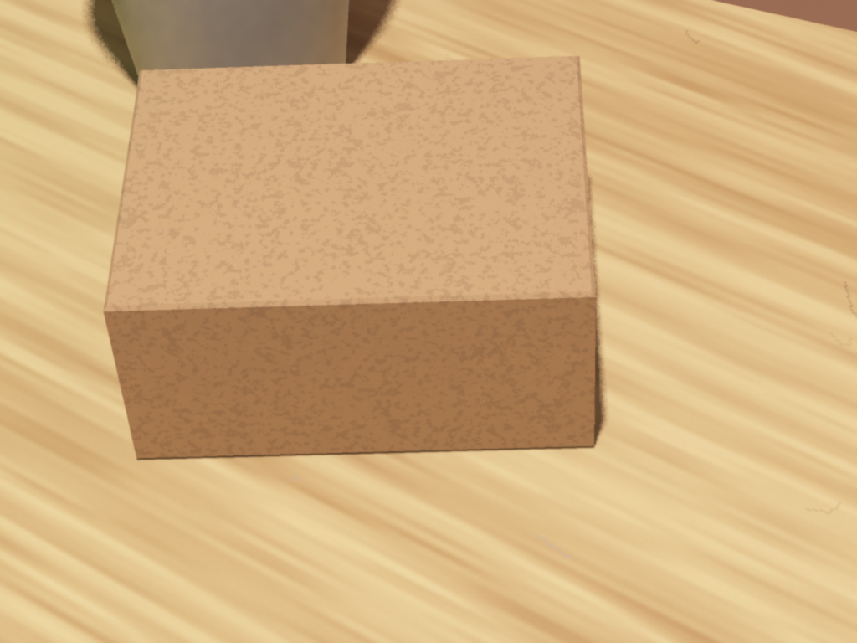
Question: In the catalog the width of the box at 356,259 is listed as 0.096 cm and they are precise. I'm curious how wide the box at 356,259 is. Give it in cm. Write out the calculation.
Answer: 0.096 cm can't be right, so I'll go by the picture.
Distance from the camera: about 43.2 cm
Edge pixels: (111, 263), (592, 250)
Apparent size = sqrt((592 - 111)^2 + (263 - 250)^2) = 481 px
Focal length: about 2160 px
Actual size = distance from the camera * apparent size / focal length = 43.2 * 481 / 2160 = 9.6 cm
